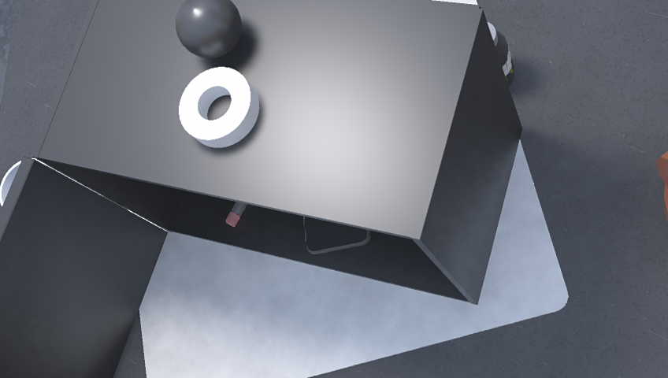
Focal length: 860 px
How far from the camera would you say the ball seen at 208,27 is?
The camera is 28 inches from the ball seen at 208,27.

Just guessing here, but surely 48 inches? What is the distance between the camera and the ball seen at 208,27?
Depth: 28 inches.

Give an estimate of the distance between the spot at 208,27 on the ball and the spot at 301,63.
My estimate is 3 inches.

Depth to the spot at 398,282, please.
36 inches from the camera.

